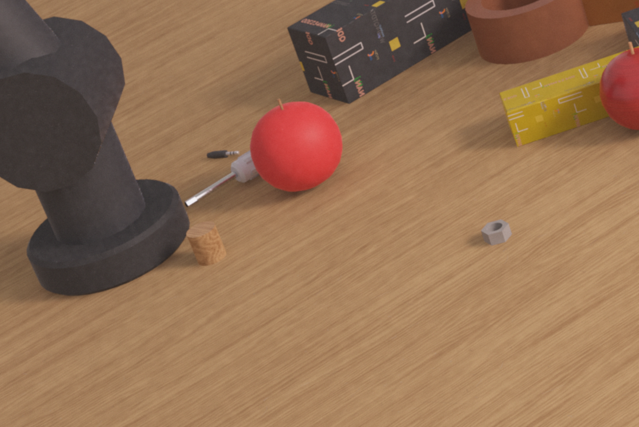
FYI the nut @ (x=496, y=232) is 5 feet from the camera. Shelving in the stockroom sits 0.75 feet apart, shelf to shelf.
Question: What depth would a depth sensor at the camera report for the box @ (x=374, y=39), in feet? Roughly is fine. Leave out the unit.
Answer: 6

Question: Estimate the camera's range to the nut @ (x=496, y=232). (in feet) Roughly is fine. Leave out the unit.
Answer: 5

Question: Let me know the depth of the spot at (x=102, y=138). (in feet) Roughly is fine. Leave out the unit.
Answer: 5

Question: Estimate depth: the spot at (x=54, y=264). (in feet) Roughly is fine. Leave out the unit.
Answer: 6

